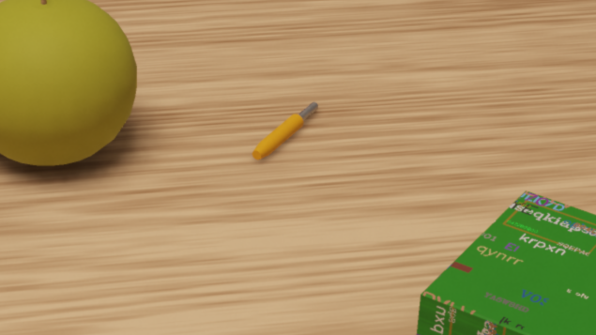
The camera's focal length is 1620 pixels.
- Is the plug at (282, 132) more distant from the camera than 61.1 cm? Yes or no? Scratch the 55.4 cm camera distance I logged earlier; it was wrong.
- Yes
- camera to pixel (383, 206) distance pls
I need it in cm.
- 70.2 cm
